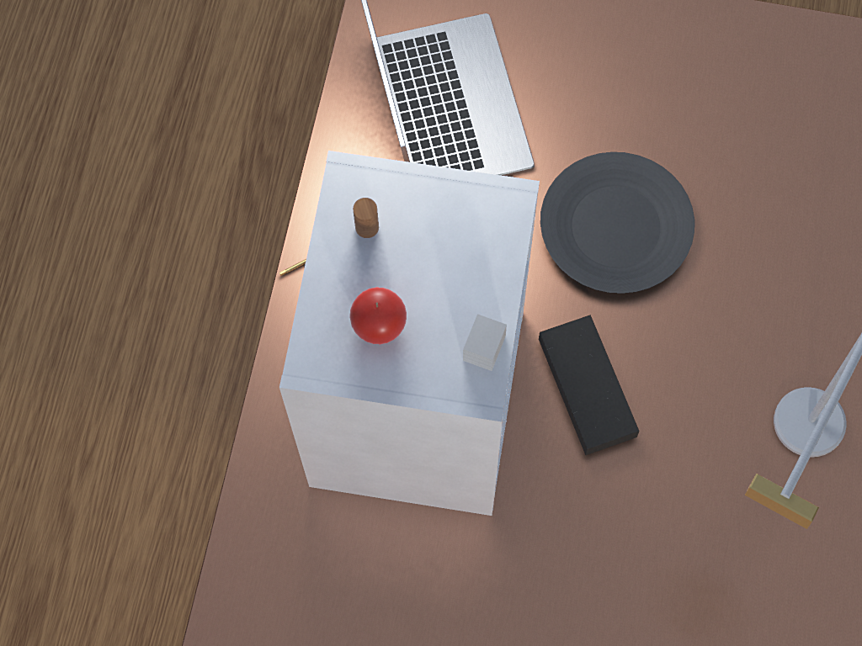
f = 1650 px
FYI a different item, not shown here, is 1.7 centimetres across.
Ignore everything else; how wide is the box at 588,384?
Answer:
About 9 centimetres across.
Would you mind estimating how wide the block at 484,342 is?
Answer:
roughly 4 centimetres
